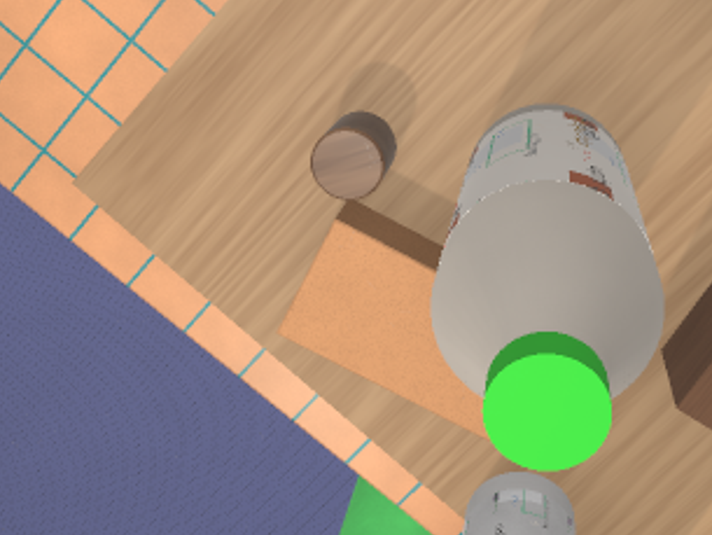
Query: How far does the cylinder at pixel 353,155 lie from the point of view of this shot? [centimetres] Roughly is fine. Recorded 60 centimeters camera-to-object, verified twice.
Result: 60 centimeters
